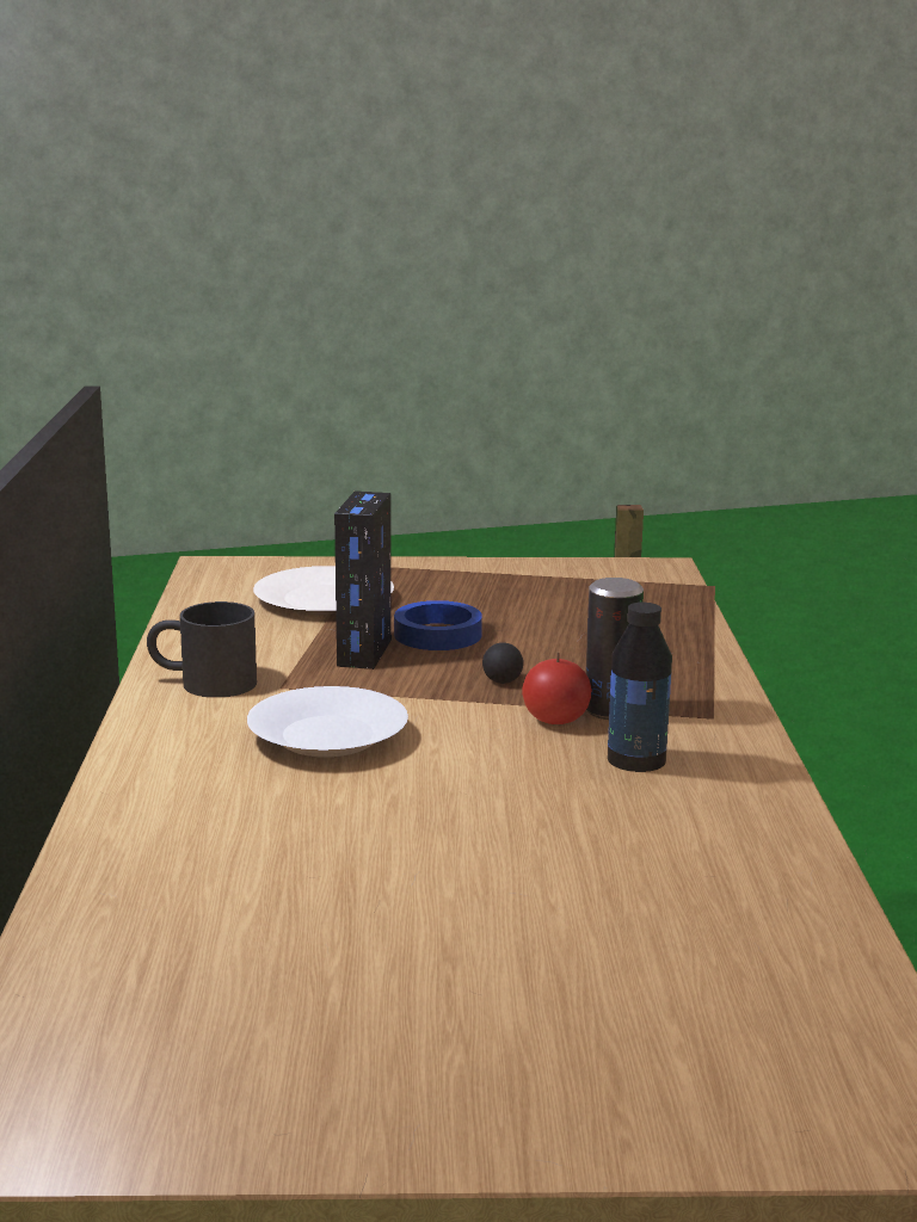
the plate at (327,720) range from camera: 155 cm.
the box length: 19 cm.
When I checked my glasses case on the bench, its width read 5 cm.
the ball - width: 4 cm.
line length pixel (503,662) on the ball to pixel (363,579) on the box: 17 cm.
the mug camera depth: 159 cm.
